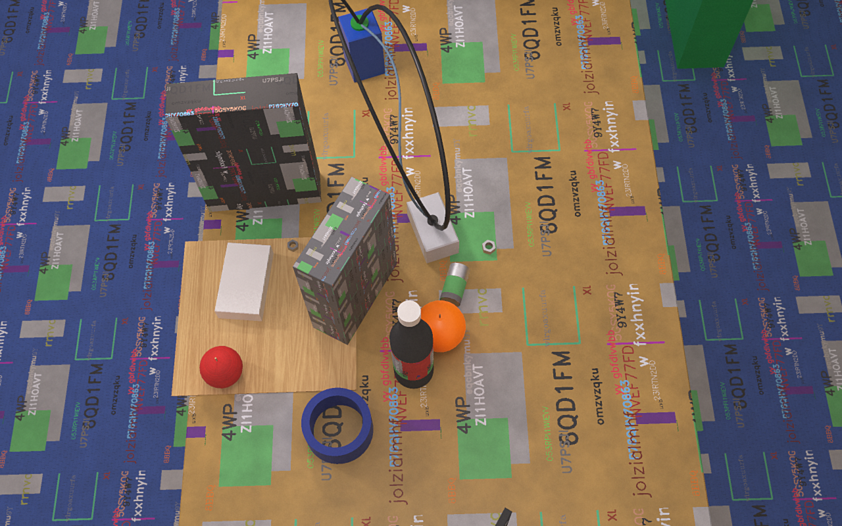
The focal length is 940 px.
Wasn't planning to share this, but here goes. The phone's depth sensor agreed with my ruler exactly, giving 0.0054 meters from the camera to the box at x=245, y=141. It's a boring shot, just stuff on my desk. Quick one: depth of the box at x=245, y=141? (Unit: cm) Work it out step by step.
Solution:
0.0054 meters can't be right, so I'll go by the picture.
True size: about 19.1 cm
Edges: (180, 148), (311, 137)
Apparent size = sqrt((311 - 180)^2 + (148 - 137)^2) = 131 px
Depth = focal length * true size / apparent size = 940 * 19.1 / 131 = 137.1 cm
